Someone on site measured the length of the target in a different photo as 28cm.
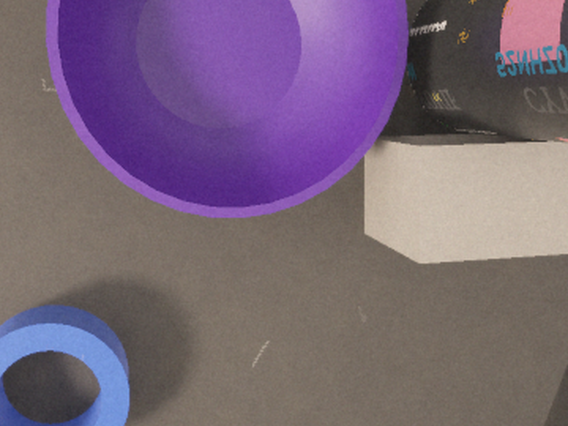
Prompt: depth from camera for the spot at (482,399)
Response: 26.6cm

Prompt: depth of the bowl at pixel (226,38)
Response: 21.9cm

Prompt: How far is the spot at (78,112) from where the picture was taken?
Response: 18.6cm

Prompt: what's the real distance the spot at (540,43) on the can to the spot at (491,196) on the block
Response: 5.4cm

